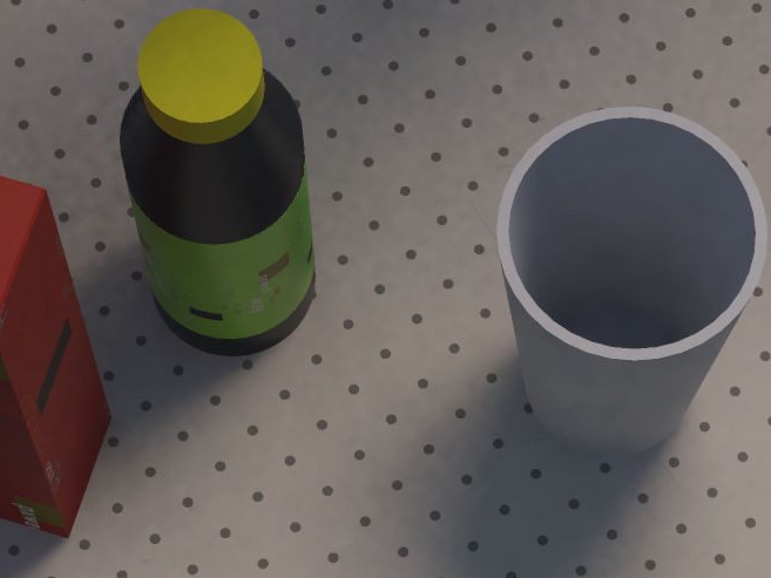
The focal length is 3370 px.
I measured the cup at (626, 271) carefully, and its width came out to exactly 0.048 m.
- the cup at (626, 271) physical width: 0.048 m
